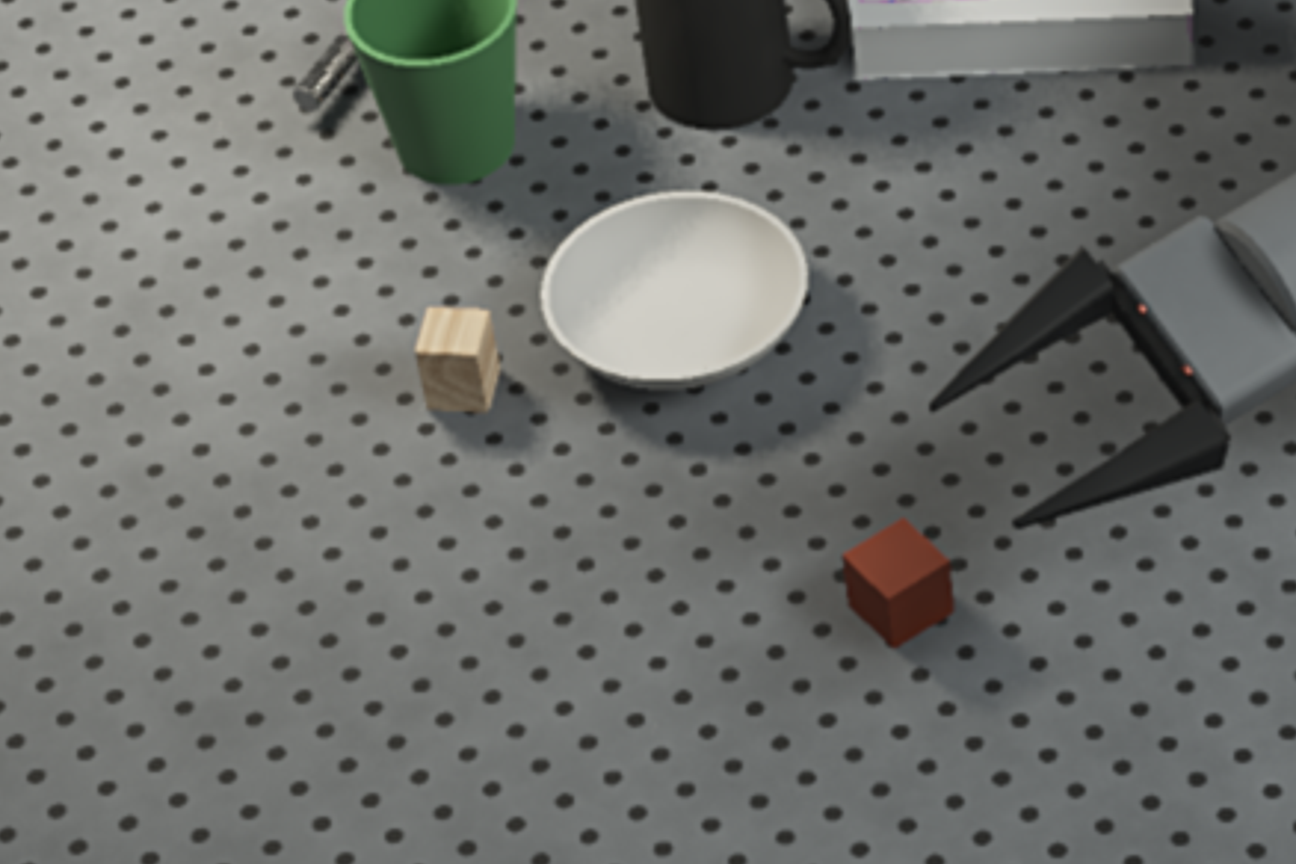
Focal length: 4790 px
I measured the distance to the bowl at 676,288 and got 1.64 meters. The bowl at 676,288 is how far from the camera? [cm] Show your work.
Distance from the camera ≈ 164.0 cm (from the question)
Answer: 164.0 cm
